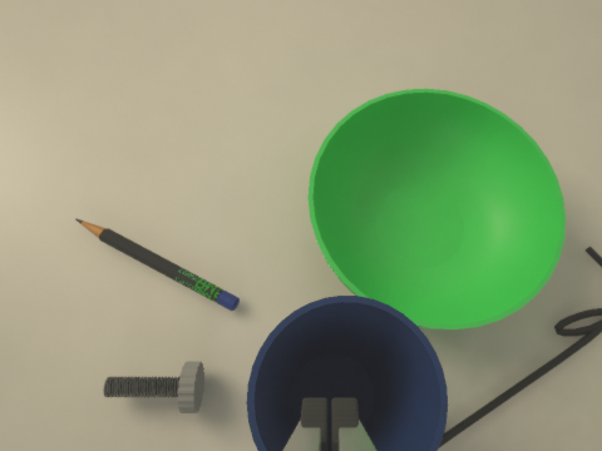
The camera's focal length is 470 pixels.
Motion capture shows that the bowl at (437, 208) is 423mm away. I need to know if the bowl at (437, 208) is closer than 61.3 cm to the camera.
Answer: Yes.
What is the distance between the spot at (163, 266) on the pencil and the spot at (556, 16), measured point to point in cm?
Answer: 49.5 cm.
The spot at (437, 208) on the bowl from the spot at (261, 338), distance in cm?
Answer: 19.4 cm.
